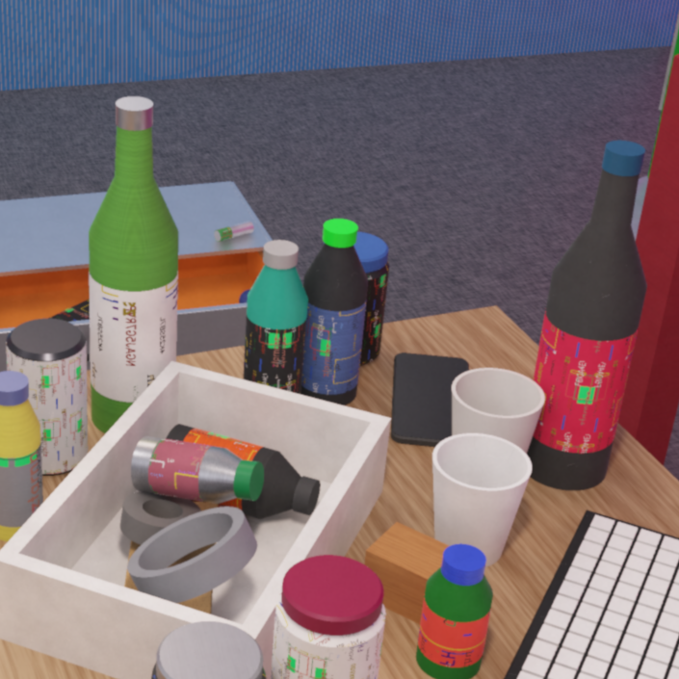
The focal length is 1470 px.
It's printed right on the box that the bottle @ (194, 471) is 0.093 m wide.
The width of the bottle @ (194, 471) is 0.093 m.
